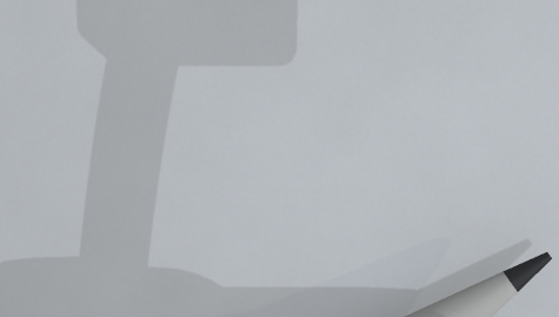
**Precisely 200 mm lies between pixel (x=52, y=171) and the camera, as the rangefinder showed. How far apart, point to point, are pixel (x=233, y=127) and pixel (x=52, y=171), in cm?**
5.7

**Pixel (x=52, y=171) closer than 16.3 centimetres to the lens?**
No

